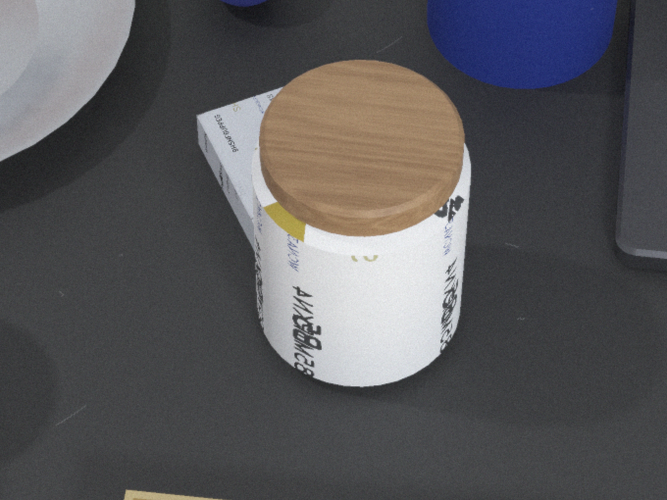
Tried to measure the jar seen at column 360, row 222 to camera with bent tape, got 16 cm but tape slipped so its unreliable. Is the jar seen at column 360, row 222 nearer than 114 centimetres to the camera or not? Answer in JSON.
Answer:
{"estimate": true}
